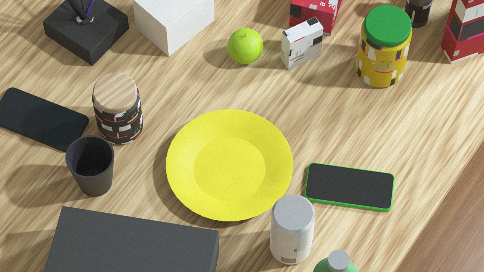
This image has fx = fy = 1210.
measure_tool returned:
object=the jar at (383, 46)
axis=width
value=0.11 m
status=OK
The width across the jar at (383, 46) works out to 0.11 m.
